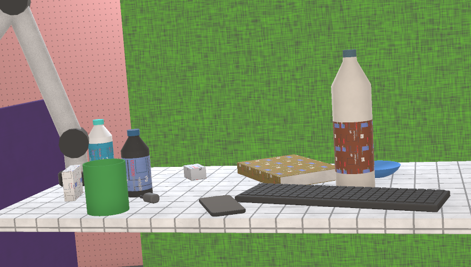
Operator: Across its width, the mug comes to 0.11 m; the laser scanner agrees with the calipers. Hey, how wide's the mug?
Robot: 0.11 m
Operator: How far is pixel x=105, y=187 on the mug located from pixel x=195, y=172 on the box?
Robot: 0.45 m
